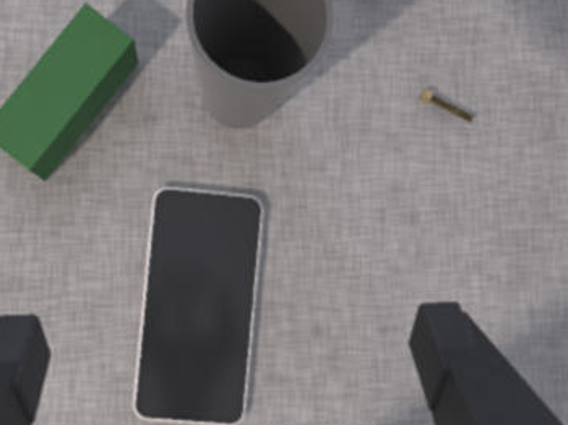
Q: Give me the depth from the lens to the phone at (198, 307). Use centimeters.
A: Its depth is about 35.6 cm.
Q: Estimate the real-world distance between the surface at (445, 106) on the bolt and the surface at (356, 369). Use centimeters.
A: approx 17.6 cm
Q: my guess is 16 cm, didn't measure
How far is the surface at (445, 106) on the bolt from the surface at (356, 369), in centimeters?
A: Close to 17.6 cm.
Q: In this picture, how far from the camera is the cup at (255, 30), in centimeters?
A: The camera is 34.8 cm from the cup at (255, 30).
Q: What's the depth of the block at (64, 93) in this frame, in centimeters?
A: Somewhere near 32.9 cm.
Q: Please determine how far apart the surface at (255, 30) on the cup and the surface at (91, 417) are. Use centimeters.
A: Straight line: 24.7 cm.
